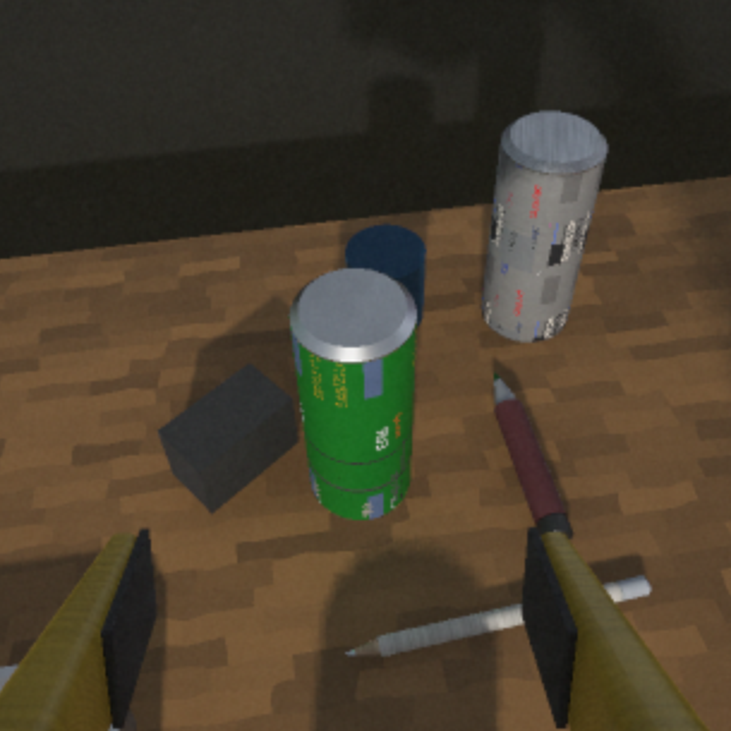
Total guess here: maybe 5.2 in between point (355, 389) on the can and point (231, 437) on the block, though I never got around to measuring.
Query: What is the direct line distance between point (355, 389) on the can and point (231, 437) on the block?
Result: 4 in.
